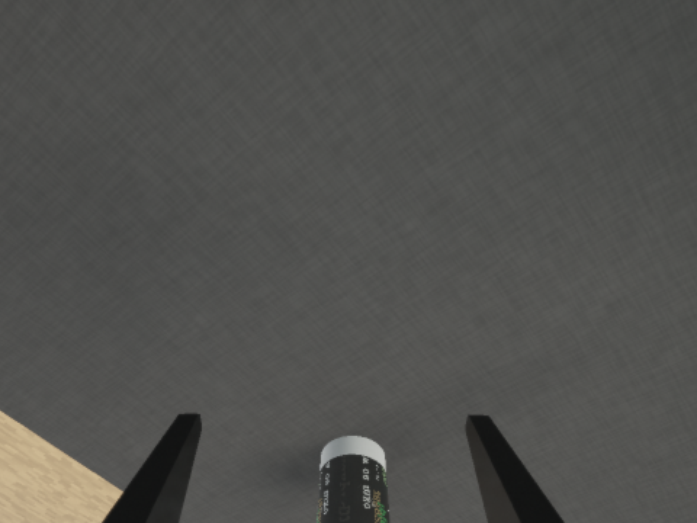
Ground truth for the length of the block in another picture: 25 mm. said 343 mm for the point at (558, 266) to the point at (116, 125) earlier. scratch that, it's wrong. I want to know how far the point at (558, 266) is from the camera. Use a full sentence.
Measured from the camera, the point at (558, 266) is 250 mm away.
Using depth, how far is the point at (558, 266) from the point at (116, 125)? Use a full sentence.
Going straight from the point at (558, 266) to the point at (116, 125) covers 238 mm.
